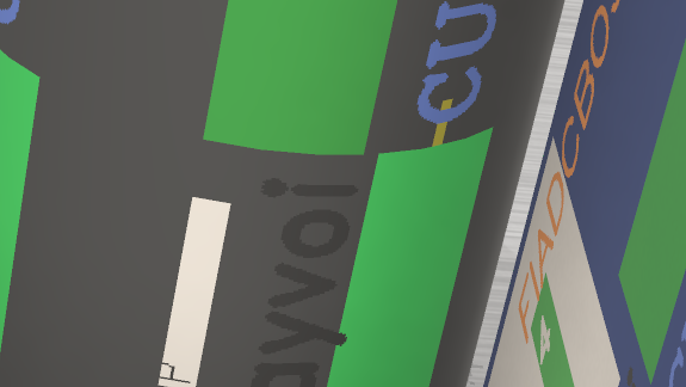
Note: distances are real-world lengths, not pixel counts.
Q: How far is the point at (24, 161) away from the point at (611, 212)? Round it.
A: ~7 cm
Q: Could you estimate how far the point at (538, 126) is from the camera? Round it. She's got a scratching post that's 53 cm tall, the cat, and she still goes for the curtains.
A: ~41 cm
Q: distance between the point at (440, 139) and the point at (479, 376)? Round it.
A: ~7 cm
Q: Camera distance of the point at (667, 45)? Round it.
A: ~24 cm
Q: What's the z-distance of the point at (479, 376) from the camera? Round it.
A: ~35 cm
